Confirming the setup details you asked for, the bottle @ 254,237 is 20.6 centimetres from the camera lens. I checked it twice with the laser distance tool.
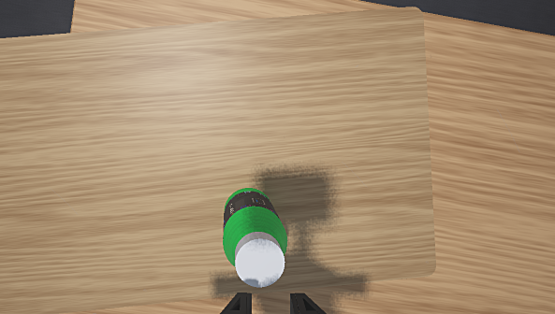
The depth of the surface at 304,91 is 31.1 centimetres.
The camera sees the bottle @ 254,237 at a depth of 20.6 centimetres.
